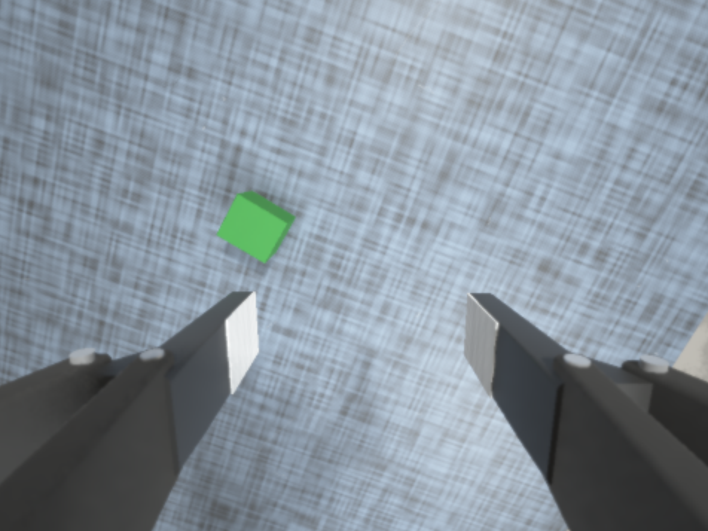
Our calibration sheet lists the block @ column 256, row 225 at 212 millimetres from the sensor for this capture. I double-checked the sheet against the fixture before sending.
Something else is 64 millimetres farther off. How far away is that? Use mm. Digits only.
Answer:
276
